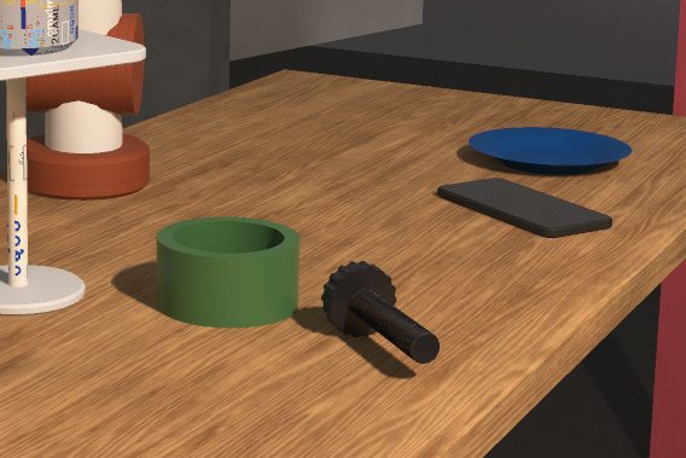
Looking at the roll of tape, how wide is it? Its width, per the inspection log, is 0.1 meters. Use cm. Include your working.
Physical span = 10.0 cm, as given
So the width is 10.0 cm.
